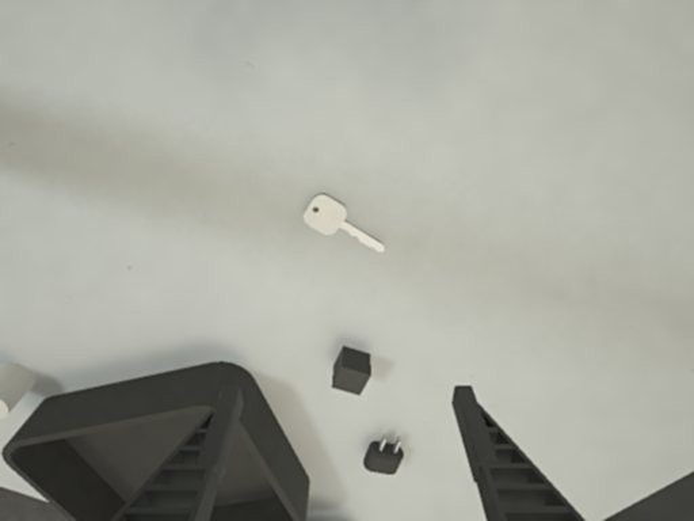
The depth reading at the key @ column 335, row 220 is 25.1 cm.
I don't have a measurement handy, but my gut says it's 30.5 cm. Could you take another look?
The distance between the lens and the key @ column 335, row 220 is 25.1 cm.
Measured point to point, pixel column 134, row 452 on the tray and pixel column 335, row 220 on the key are 29.6 cm apart.
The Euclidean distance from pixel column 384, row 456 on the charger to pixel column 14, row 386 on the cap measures 29.4 cm.
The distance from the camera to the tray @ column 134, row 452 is 37.1 cm.
